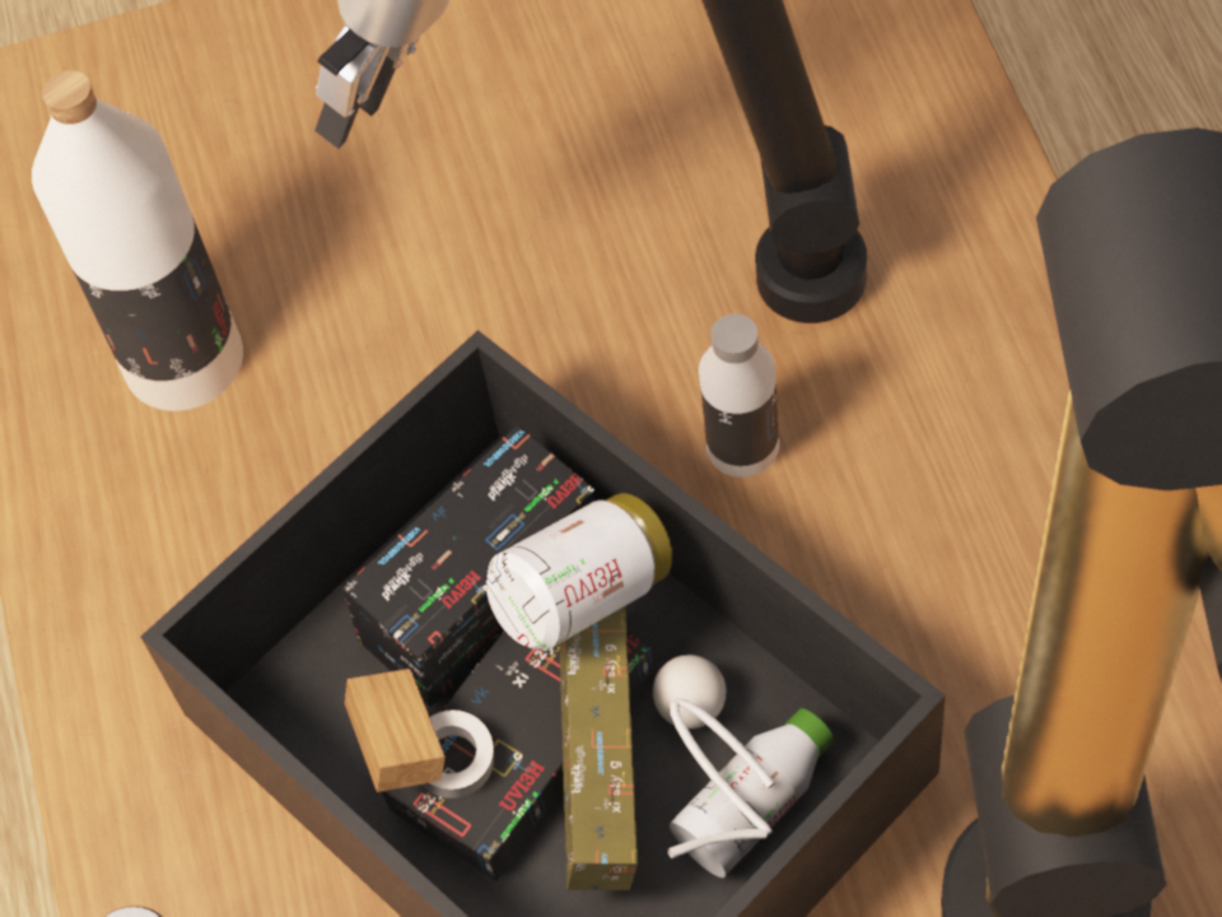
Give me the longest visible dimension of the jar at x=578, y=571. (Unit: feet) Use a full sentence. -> The span of the jar at x=578, y=571 along its longest direction is 0.4 ft.
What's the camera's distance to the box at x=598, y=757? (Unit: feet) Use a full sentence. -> The distance from the camera to the box at x=598, y=757 is 5 ft.
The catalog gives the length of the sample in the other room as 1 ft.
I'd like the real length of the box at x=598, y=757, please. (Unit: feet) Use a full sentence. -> The true length of the box at x=598, y=757, not its pixel size, is 0.5 ft.
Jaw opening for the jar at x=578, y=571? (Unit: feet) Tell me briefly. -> For the jar at x=578, y=571, the width is 0.2 ft.
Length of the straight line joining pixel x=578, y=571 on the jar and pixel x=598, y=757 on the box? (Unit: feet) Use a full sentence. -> The straight-line distance between pixel x=578, y=571 on the jar and pixel x=598, y=757 on the box is 0.4 ft.
